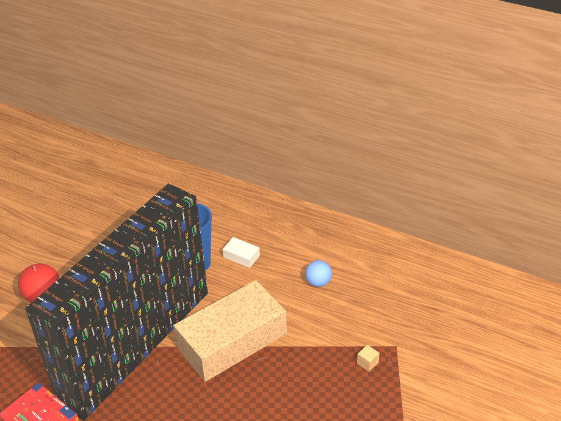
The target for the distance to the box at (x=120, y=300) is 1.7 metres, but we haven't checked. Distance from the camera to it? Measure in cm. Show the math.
Actual size: about 30.2 cm
Endpoints: (46, 372), (198, 220)
Size in the image = sqrt((198 - 46)^2 + (372 - 220)^2) = 215 px
Focal length: about 900 px
Distance = focal length * actual size / size in the image = 900 * 30.2 / 215 = 126.4 cm
